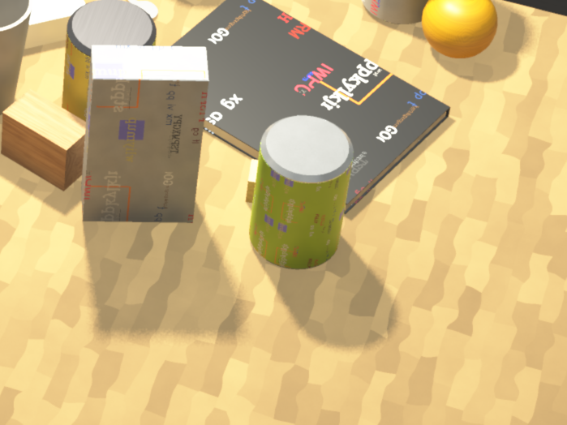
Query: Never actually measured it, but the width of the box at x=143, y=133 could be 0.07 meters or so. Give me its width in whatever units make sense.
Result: 0.09 meters wide.
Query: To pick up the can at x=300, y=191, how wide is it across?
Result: It measures about 0.07 meters.
